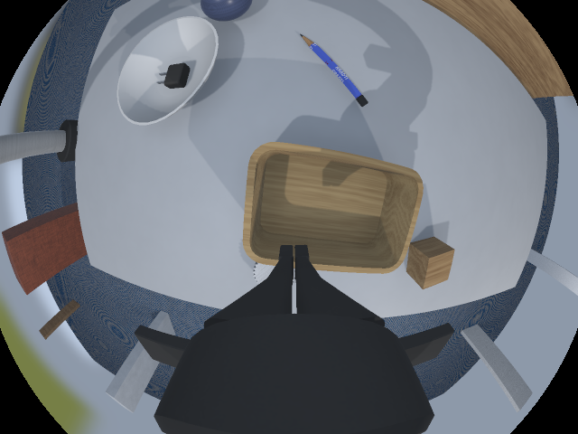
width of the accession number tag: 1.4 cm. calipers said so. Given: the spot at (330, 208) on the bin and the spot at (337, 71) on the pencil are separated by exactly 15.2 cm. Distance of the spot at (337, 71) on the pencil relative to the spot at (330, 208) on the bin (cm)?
15.2 cm

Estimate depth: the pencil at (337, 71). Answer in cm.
16 cm

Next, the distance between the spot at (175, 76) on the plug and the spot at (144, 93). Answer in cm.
5.8 cm

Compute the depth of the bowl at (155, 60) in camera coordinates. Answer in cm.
14.5 cm

